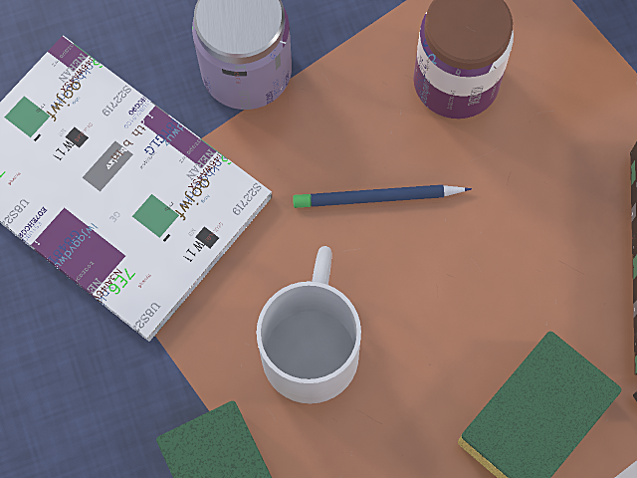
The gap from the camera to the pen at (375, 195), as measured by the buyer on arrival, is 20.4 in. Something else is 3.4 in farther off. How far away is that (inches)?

23.8 in

